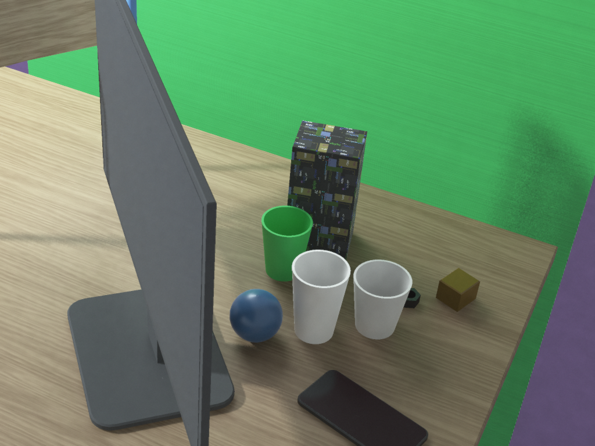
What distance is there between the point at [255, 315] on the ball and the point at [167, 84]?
about 0.791 metres
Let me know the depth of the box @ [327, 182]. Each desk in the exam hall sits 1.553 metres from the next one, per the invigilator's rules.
about 1.309 metres
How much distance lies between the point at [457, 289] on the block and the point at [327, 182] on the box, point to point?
about 0.222 metres
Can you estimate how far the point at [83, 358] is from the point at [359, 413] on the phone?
about 0.336 metres
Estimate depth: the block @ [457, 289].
about 1.301 metres
